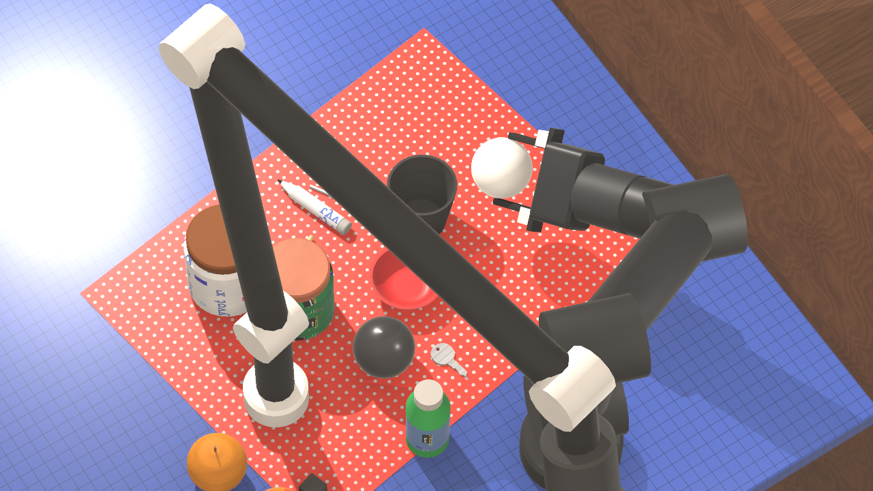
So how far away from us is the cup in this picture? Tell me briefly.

Approximately 11.2 ft.

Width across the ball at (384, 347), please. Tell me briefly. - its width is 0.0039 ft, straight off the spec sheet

Roughly 0.2 ft. The 0.0039 ft figure must have the wrong number or unit.

